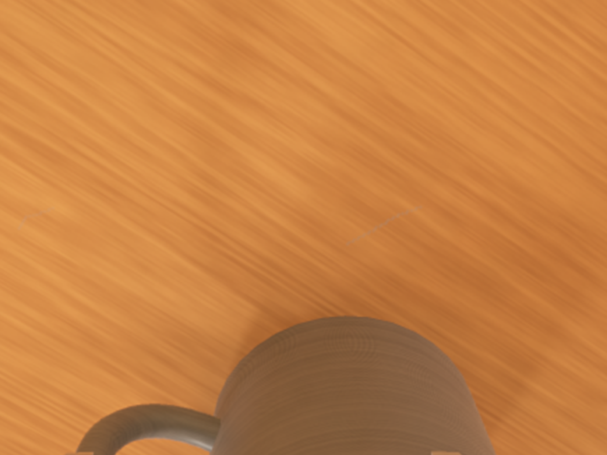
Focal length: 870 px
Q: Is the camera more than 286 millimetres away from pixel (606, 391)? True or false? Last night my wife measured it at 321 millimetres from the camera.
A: true
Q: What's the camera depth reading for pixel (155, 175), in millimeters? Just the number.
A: 286
